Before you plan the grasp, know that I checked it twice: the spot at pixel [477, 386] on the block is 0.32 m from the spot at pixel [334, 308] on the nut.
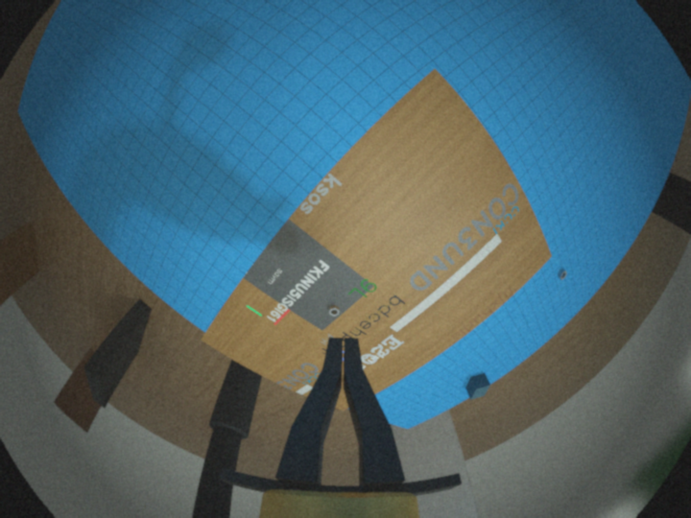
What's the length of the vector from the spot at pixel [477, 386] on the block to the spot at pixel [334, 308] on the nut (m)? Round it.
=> 0.32 m.
